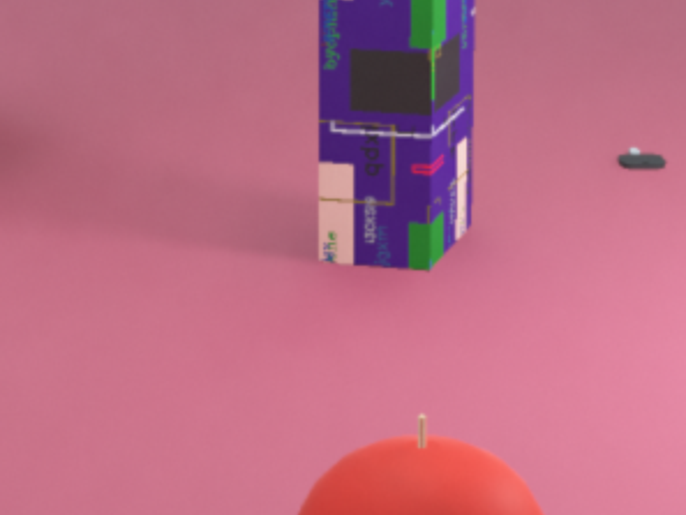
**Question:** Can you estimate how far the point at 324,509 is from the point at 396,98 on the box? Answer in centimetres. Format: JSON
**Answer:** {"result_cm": 48.7}

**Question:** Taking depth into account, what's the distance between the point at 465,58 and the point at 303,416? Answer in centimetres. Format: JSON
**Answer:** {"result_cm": 31.7}

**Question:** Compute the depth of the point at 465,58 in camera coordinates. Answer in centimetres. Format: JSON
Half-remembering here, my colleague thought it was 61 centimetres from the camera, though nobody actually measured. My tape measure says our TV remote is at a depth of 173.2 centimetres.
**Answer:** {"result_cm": 125.7}

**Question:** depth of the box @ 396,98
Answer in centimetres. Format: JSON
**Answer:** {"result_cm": 119.6}

